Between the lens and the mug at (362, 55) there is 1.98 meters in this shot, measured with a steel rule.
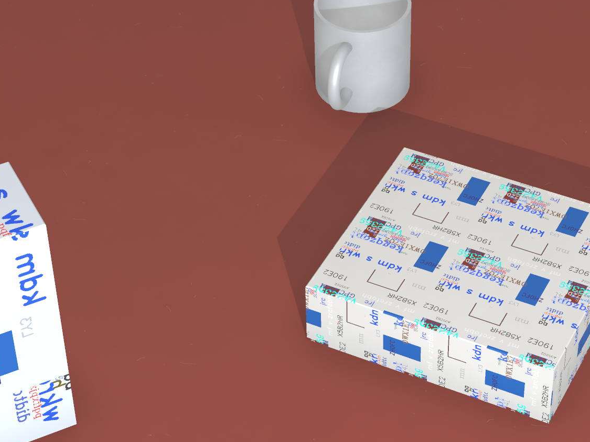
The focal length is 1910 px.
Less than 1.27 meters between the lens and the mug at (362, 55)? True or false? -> false
